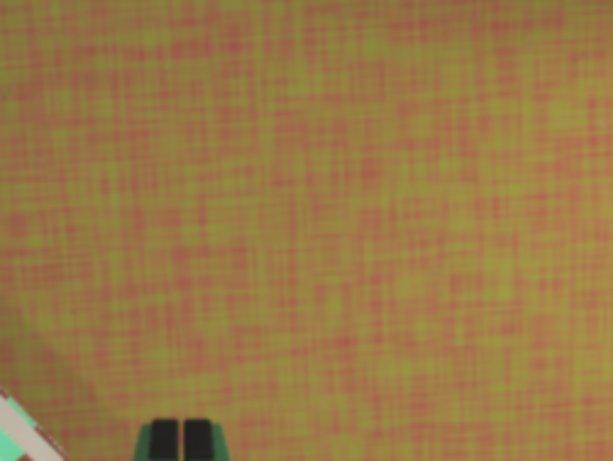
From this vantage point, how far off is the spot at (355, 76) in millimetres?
282mm.
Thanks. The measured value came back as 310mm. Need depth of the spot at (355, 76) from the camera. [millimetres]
310mm.
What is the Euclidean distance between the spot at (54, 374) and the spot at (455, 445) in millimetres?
182mm.
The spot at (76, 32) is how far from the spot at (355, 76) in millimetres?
118mm.
